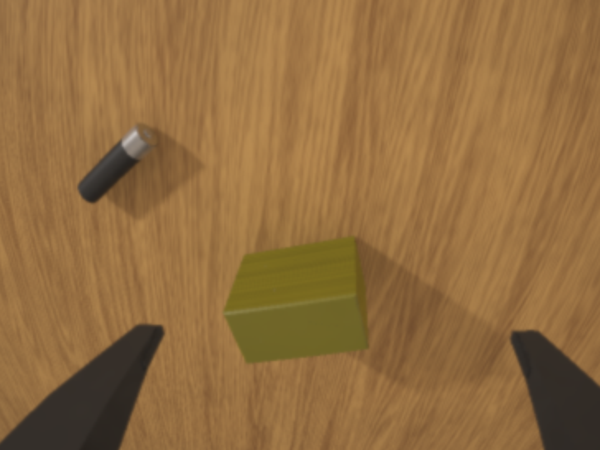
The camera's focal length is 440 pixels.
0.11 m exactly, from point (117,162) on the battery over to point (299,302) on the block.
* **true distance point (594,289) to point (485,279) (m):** 0.08
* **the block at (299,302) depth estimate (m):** 0.19
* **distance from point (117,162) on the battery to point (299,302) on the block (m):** 0.11
